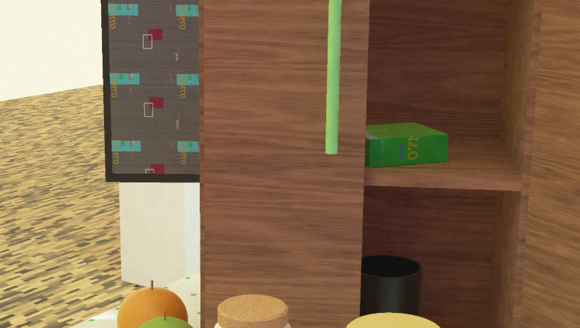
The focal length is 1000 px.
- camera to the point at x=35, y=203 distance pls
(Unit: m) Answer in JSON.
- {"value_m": 4.138}
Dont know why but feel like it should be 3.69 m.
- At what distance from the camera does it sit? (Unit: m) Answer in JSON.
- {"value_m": 4.138}
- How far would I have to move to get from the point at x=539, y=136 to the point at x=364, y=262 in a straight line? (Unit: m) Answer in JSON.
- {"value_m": 0.271}
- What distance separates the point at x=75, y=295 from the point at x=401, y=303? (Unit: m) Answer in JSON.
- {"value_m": 2.223}
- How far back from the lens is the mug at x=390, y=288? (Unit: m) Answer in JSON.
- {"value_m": 1.026}
